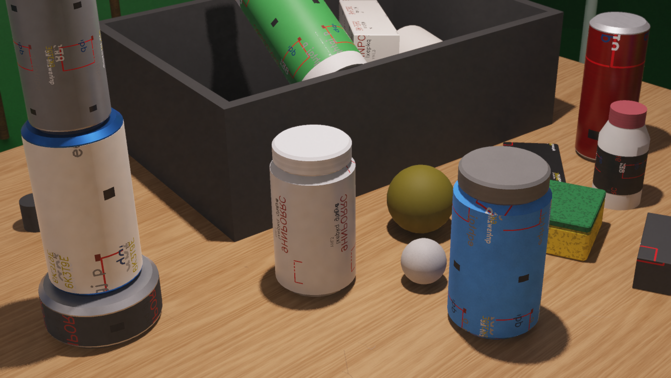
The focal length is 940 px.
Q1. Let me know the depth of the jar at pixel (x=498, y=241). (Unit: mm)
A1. The jar at pixel (x=498, y=241) sits about 616 millimeters away.

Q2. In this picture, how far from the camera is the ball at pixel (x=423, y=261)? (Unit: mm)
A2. I'd say 701 millimeters.

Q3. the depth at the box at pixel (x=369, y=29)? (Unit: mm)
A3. That's 879 millimeters.

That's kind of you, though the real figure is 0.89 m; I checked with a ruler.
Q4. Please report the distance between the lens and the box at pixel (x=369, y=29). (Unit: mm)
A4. 890 millimeters, going by the figure you gave.

